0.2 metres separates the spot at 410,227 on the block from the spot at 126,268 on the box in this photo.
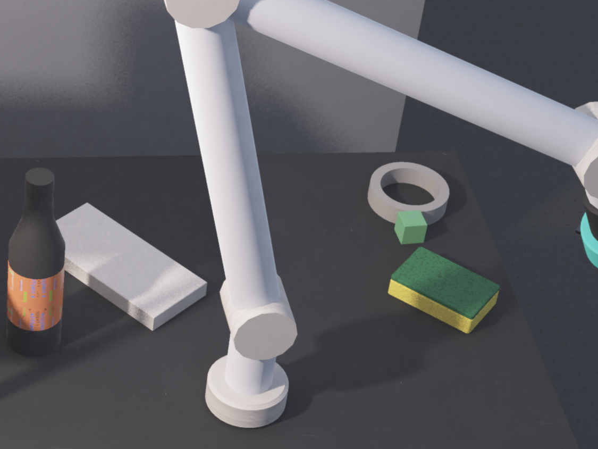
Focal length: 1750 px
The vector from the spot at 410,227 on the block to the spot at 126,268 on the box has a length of 0.2 metres.
